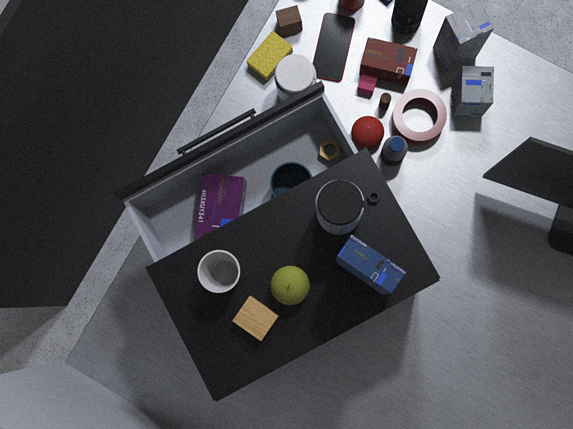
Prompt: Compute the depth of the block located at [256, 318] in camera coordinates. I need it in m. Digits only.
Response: 1.25

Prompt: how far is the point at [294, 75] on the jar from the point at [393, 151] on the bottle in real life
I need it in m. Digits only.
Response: 0.26

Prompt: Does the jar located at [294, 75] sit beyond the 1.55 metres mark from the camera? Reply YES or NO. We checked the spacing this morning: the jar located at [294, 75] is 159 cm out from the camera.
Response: YES

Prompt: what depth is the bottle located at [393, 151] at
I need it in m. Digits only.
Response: 1.59

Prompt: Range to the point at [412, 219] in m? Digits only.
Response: 1.7

